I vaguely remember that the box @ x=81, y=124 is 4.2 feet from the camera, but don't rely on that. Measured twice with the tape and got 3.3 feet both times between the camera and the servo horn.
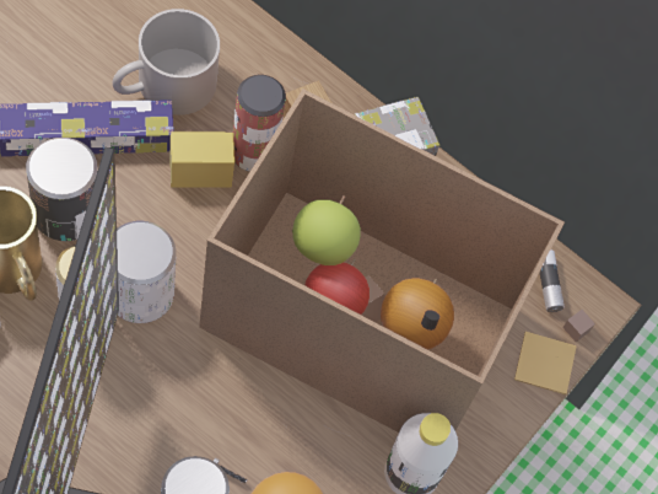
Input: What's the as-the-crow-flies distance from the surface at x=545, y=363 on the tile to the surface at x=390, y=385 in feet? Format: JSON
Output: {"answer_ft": 0.8}
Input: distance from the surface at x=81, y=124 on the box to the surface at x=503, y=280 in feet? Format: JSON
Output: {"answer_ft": 1.7}
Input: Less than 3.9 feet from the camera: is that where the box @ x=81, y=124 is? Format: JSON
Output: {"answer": false}
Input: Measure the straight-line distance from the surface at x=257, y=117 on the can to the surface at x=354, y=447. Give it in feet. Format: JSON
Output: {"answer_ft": 1.2}
